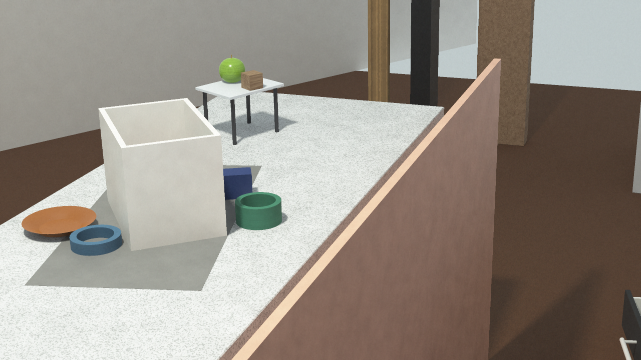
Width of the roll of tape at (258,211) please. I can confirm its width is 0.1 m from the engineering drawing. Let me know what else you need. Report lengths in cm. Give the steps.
Physical span ≈ 10.0 cm (given)
Answer: 10.0 cm
